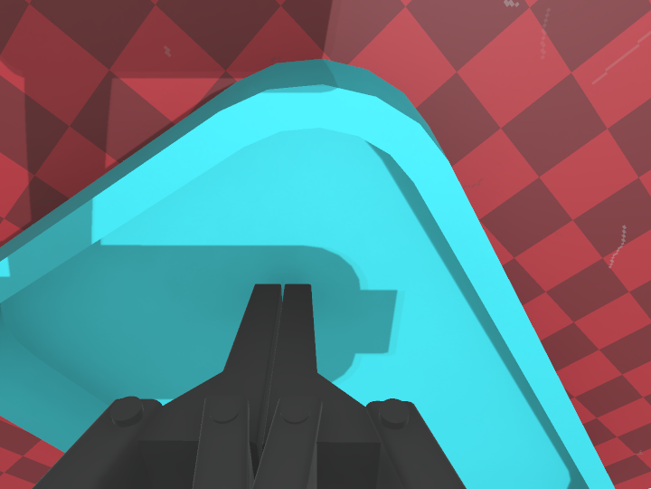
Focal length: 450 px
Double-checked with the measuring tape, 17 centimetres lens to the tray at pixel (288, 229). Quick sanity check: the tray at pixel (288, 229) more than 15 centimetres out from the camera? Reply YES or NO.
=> YES
